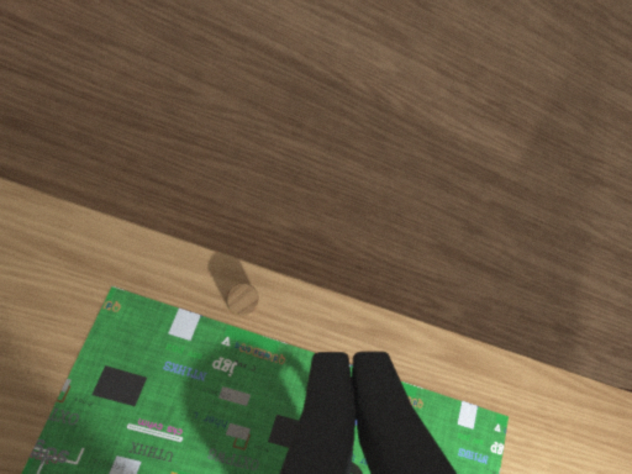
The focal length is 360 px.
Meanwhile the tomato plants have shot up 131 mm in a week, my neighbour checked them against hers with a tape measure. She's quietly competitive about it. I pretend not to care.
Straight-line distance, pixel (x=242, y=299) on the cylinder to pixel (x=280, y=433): 160 mm.
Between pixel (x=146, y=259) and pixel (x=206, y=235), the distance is 707 mm.
